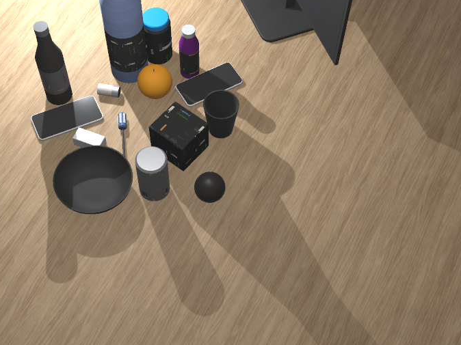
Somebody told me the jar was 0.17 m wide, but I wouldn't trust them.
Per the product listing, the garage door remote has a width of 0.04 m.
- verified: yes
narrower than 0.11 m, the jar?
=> Yes.
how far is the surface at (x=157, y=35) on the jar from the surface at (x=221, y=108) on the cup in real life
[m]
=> Approx. 0.22 m.
